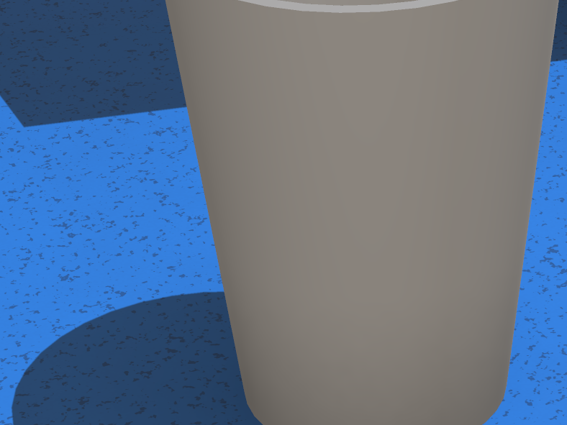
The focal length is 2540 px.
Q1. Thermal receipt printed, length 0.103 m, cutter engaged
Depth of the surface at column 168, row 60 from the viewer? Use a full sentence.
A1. The surface at column 168, row 60 has a depth from the camera of 0.667 m.

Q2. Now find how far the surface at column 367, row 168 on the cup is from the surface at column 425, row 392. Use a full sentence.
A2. The 3D distance between the surface at column 367, row 168 on the cup and the surface at column 425, row 392 comes to 0.056 m.

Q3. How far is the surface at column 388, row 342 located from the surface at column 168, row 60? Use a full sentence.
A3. The distance from the surface at column 388, row 342 to the surface at column 168, row 60 is 0.197 m.

